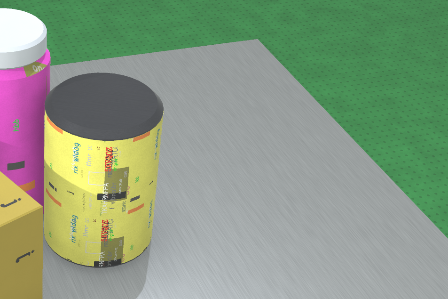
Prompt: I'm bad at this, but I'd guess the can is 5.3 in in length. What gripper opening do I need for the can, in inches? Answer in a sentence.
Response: I'd say 2.8 in.

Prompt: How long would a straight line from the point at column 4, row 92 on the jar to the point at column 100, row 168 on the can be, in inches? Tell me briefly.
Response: Close to 3 in.

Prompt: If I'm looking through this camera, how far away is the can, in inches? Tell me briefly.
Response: Maybe 21.9 in.

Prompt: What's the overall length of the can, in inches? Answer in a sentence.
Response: It's 5 in long.

